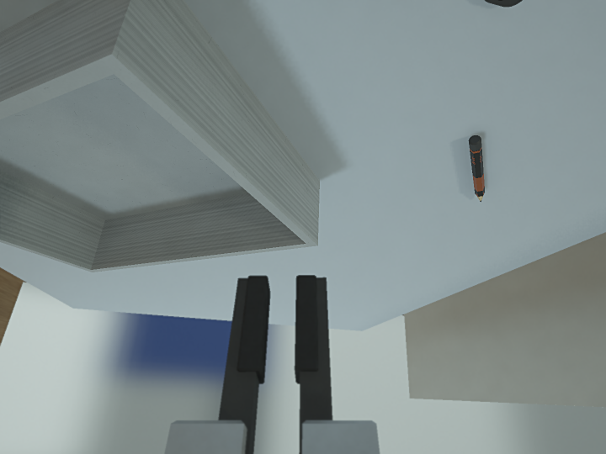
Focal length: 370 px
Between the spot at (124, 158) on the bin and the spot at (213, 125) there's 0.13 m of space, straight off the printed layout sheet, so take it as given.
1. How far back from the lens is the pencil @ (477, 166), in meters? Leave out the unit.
0.245
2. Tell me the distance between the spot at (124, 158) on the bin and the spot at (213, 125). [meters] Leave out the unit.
0.13
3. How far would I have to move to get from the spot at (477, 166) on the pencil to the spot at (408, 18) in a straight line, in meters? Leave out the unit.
0.121
